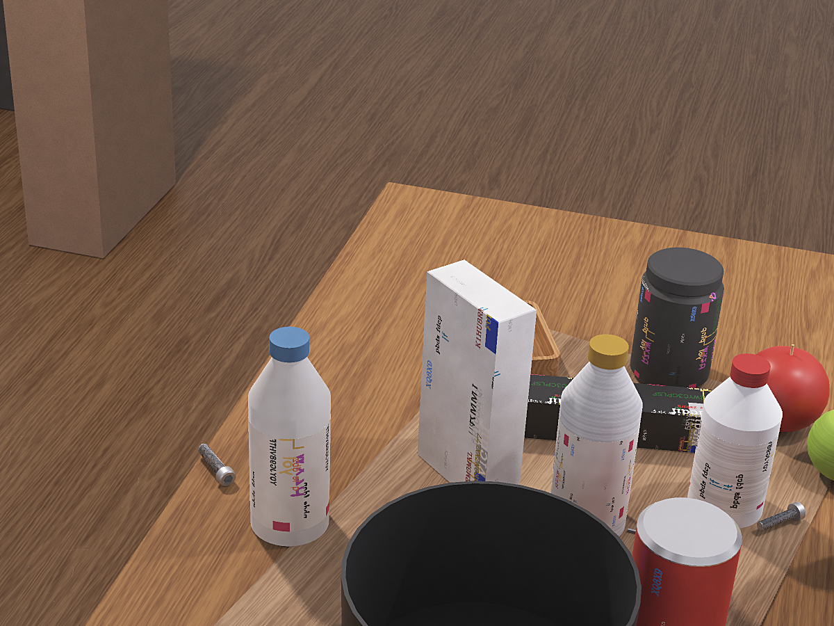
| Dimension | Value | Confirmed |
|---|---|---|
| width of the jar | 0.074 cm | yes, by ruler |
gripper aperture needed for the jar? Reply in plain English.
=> It looks closer to 0.074 m, so I'd double-check that 0.074 cm.
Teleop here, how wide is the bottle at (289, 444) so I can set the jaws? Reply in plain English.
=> Roughly 0.062 m.
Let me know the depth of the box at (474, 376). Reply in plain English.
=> Around 1.186 m.
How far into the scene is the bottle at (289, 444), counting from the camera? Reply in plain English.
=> Close to 1.134 m.
